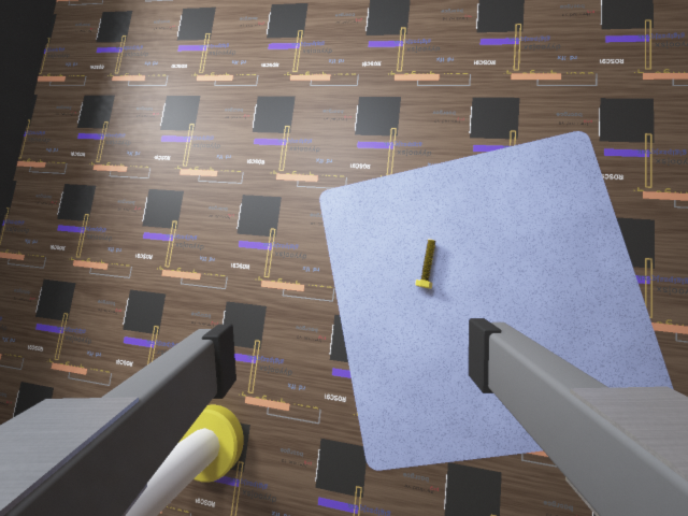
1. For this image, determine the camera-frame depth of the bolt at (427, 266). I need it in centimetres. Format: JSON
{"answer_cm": 40.4}
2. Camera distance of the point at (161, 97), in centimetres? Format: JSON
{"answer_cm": 51.8}
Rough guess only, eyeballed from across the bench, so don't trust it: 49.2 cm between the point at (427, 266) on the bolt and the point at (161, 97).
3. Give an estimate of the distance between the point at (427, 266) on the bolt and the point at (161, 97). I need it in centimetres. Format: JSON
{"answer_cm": 50.7}
